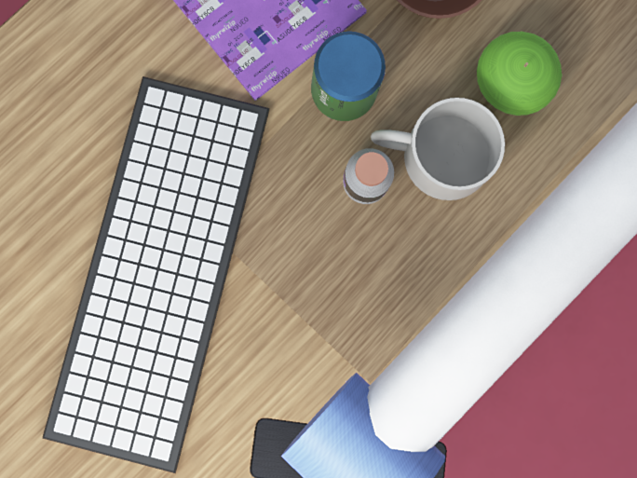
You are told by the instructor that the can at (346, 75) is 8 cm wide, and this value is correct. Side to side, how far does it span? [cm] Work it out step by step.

Physical size = 8.0 cm (as stated)
So the width is 8.0 cm.
